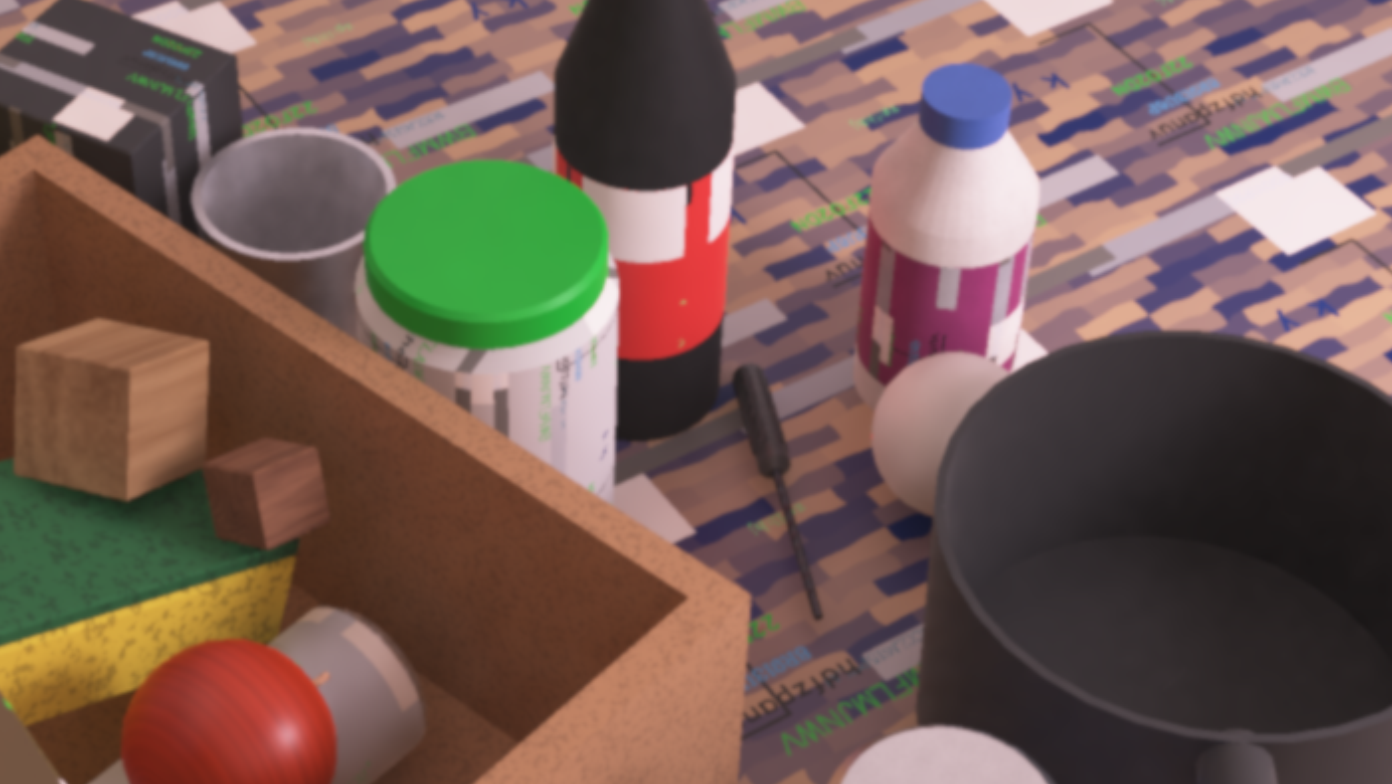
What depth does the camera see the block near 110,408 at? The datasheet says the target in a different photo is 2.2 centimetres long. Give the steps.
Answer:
Actual size ≈ 5.6 cm
Endpoints: (16, 406), (205, 412)
Size in pixels = √((205 − 16)² + (412 − 406)²) = 189 px
Focal length ≈ 3010 px
Distance from the camera = focal length × actual size / size in pixels = 3010 × 5.6 / 189 = 89.2 cm
